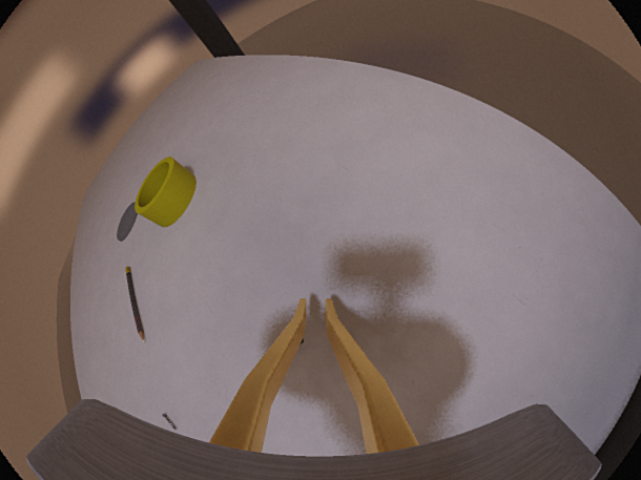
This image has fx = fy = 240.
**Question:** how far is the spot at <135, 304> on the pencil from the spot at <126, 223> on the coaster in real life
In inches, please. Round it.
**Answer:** 8 inches

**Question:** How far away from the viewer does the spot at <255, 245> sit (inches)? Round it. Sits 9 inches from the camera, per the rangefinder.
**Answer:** 9 inches

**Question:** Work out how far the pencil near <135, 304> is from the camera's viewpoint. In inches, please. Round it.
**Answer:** 10 inches

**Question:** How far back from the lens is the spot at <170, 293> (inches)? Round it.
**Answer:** 10 inches

